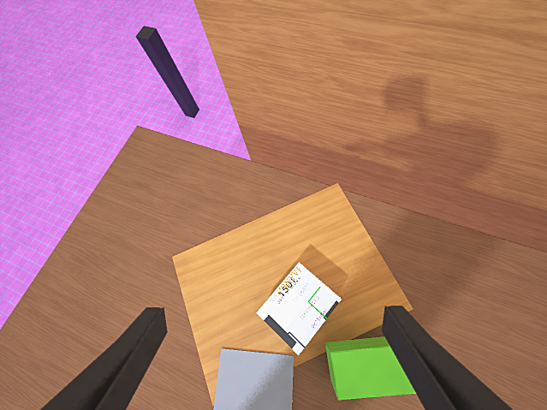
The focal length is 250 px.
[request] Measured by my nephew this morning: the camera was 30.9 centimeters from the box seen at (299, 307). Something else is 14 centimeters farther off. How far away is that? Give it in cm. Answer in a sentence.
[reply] Going by the figure you gave, it's 44.9 centimeters.
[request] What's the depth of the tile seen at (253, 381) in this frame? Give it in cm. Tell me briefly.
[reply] 33.1 centimeters from the camera.
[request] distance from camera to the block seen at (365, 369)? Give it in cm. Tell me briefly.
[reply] Depth: 27 centimeters.
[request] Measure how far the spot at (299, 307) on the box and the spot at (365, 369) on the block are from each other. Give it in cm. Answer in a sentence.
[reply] I get 9.4 centimeters.
